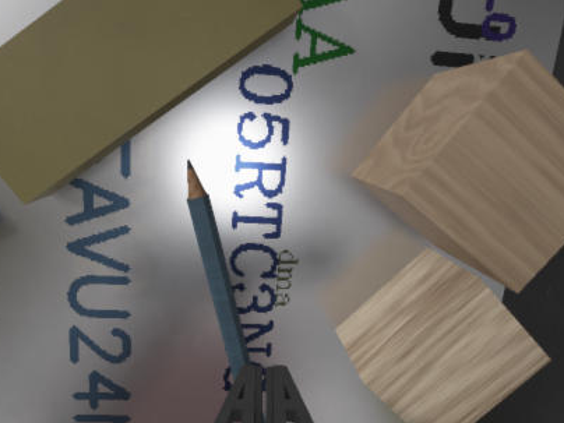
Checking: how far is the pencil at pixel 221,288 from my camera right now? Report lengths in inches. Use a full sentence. Along the camera's viewing axis, the pencil at pixel 221,288 is 6 inches out.
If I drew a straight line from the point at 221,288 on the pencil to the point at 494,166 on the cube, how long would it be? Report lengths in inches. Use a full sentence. In the real scene, the point at 221,288 on the pencil and the point at 494,166 on the cube are separated by 3.9 inches, point to point.
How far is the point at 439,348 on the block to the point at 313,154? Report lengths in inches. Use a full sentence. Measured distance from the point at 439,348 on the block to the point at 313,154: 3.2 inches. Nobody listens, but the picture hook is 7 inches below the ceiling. Measured in 3D, the distance from the point at 439,348 on the block to the point at 313,154 is 3.2 inches.
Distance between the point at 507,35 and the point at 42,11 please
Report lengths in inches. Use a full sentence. A string stretched from the point at 507,35 to the point at 42,11 would measure 6.5 inches.
